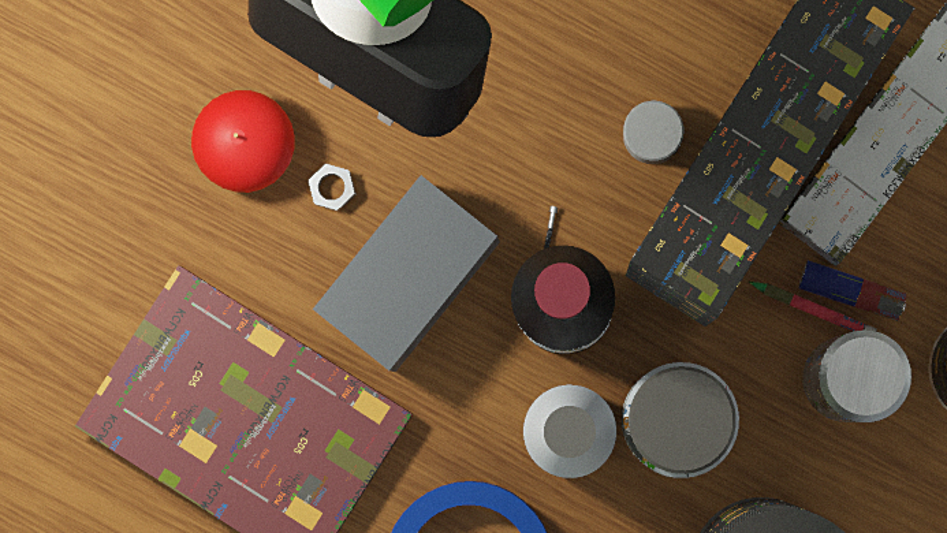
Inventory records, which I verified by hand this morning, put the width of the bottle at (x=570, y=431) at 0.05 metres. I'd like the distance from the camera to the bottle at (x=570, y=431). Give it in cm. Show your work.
Actual span = 5.0 cm (from the question)
Edge pixels: (524, 431), (615, 431)
Span in pixels = 615 − 524 = 91 px
Focal length ≈ 2910 px
Distance from the camera = focal length × actual span ÷ span in pixels = 2910 × 5.0 ÷ 91 = 159.9 cm
